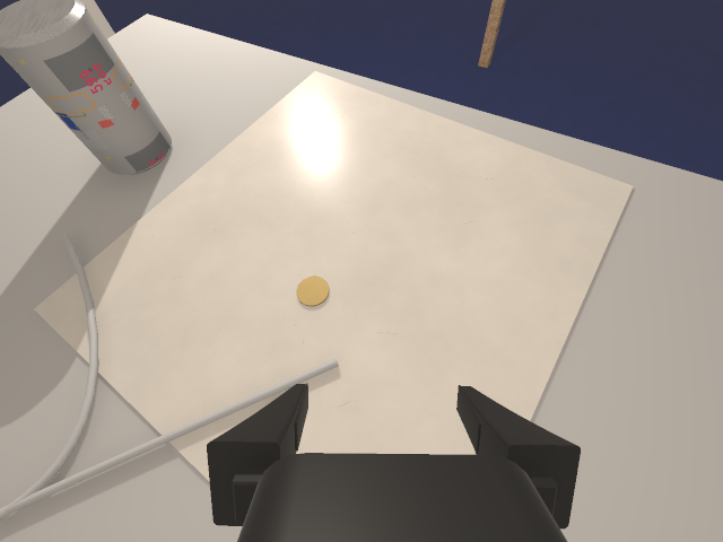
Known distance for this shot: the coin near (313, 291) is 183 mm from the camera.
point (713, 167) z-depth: 885 mm.
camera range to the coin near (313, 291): 183 mm.
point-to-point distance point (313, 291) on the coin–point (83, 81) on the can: 164 mm.
